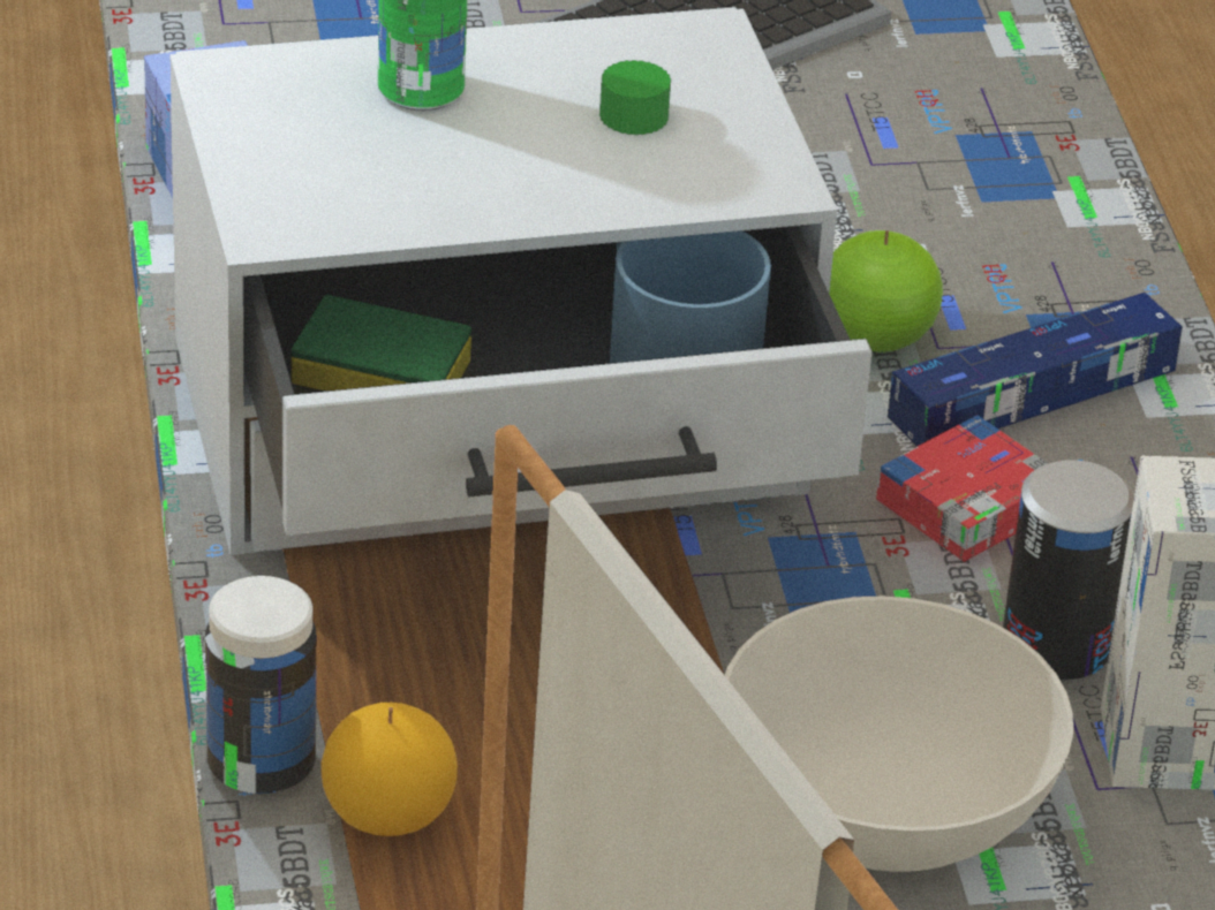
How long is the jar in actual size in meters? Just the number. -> 0.13
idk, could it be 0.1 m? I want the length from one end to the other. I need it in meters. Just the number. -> 0.13
